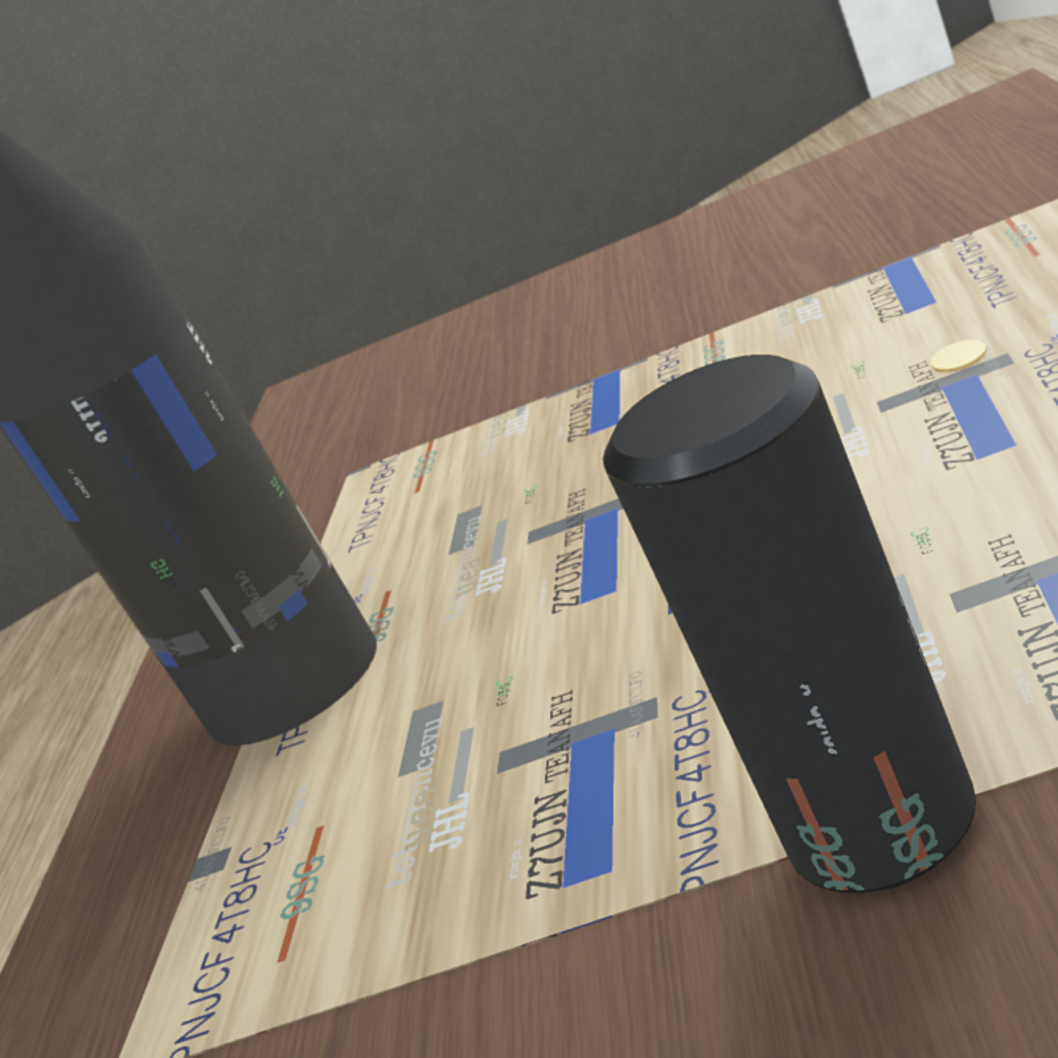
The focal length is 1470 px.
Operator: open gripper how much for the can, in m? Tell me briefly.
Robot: Measured across, the can comes to 0.051 meters.
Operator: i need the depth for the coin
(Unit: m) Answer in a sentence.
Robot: Relative to the camera, the coin sits at a depth of 0.623 meters.
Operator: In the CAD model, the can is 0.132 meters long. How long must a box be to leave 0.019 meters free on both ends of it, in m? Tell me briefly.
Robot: That comes to 0.17 meters.
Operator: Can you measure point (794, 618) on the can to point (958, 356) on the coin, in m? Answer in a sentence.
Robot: The 3D distance between point (794, 618) on the can and point (958, 356) on the coin comes to 0.303 meters.
